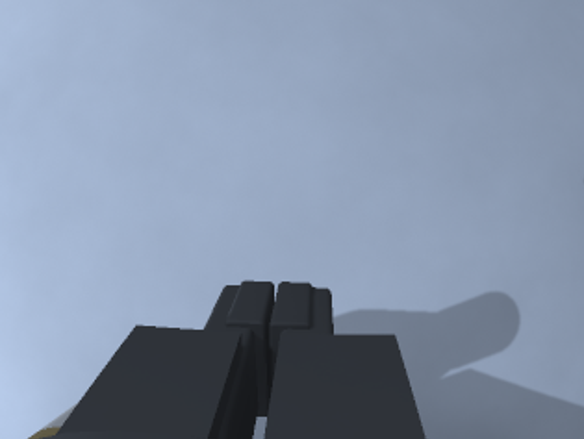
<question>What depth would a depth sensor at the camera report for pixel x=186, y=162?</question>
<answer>around 23.9 cm</answer>
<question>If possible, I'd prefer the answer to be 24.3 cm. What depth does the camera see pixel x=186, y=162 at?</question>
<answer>around 23.9 cm</answer>
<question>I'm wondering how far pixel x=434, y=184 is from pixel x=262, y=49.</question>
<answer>around 12.7 cm</answer>
